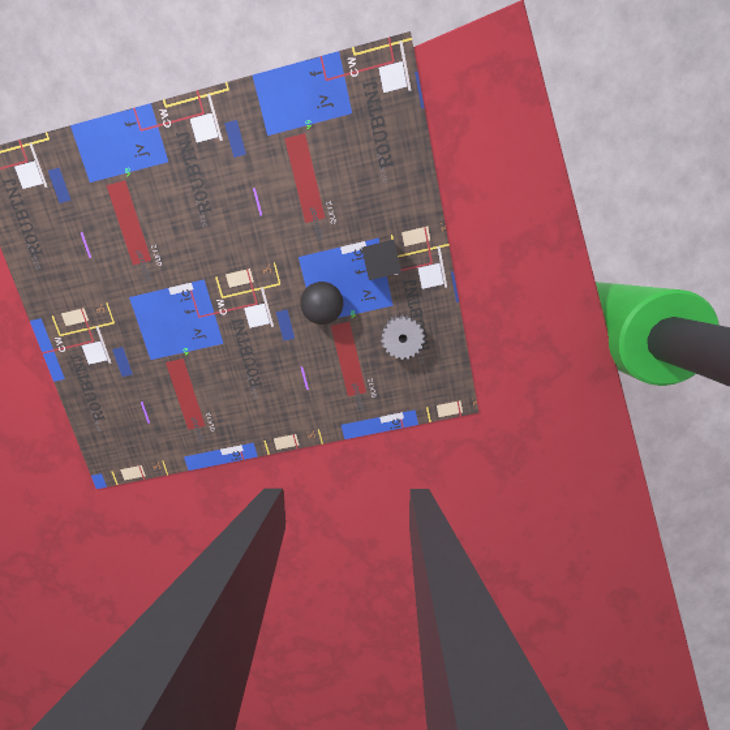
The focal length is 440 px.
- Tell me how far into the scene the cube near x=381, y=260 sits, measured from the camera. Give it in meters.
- roughly 0.388 m
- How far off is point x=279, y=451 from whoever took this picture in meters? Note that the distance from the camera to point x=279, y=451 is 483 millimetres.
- 0.483 m
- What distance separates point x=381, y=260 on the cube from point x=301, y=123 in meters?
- roughly 0.147 m
